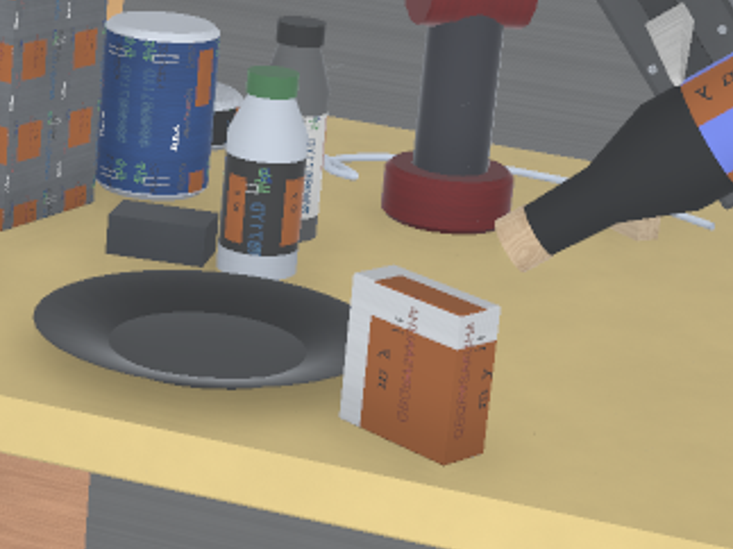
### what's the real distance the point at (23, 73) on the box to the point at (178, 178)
15 cm

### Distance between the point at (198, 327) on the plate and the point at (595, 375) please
21.6 cm

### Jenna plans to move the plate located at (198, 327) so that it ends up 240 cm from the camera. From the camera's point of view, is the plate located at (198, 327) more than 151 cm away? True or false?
False

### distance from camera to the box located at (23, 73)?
138.1 cm

